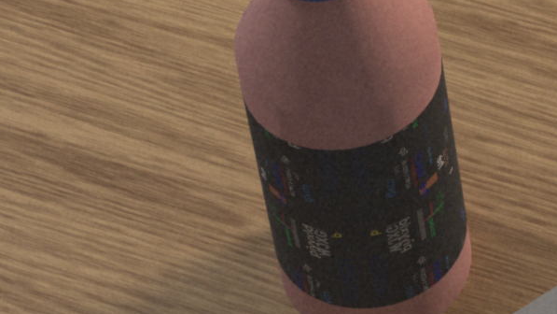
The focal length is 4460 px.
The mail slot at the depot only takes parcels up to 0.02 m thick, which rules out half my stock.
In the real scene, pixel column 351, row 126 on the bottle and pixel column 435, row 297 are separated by 0.09 m, point to point.
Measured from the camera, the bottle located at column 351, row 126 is 1.27 m away.
